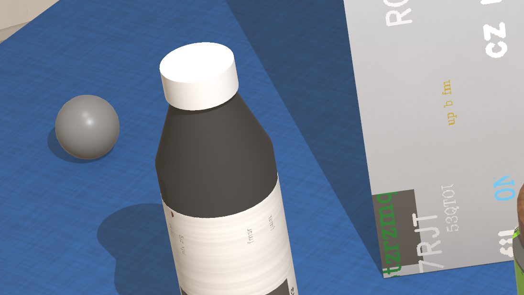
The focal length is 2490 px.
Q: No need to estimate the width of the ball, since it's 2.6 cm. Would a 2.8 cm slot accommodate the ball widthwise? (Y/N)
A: Y.
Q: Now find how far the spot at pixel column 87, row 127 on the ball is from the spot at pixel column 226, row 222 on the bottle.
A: It comes to 17.4 cm.
